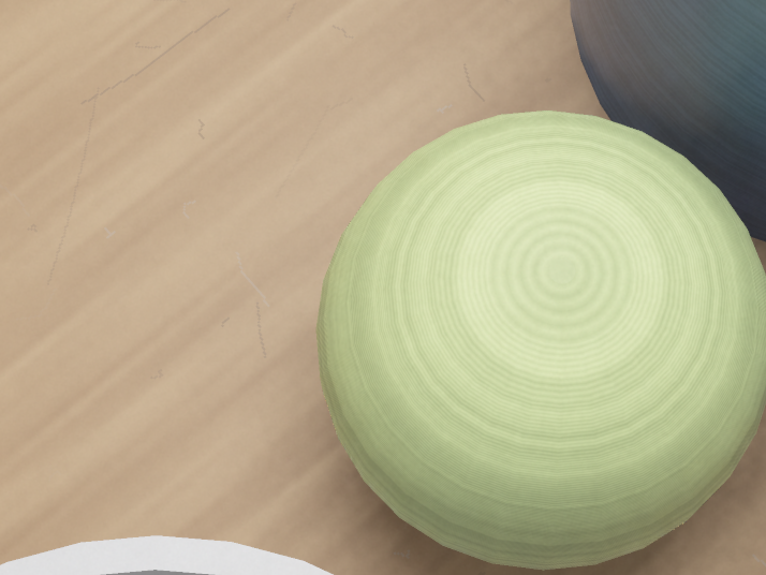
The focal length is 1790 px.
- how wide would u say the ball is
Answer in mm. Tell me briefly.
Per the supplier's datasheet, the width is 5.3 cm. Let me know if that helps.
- 53 mm wide.
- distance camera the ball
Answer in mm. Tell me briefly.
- The camera is 192 mm from the ball.
